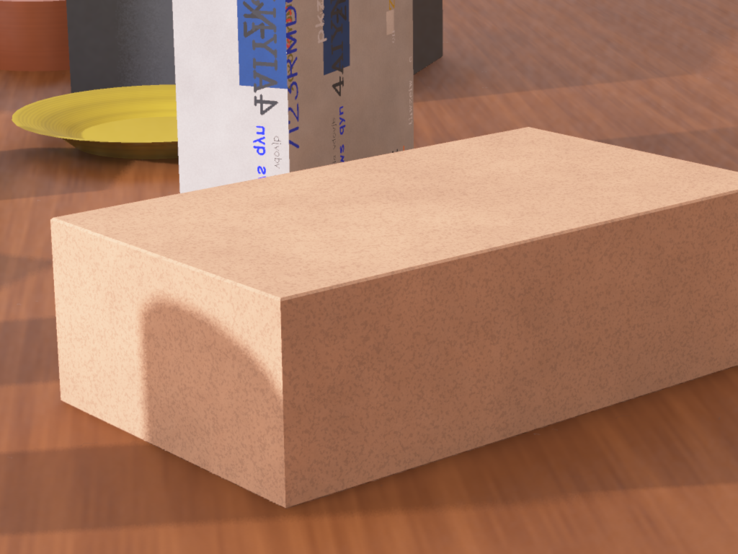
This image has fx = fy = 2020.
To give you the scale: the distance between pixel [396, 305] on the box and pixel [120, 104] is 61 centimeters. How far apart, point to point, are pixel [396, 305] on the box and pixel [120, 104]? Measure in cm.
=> 61 centimeters
